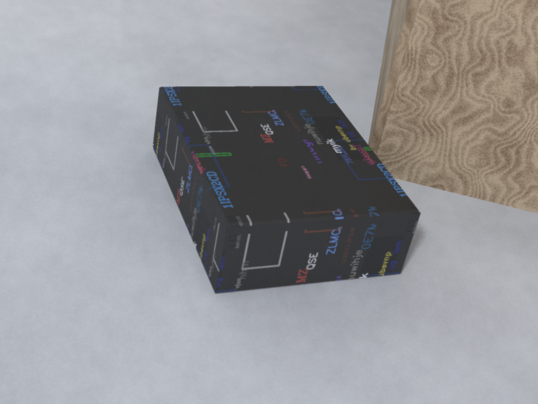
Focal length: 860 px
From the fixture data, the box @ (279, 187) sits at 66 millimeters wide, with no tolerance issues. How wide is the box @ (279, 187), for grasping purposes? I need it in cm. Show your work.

Actual span = 6.6 cm, as given
So the width is 6.6 cm.
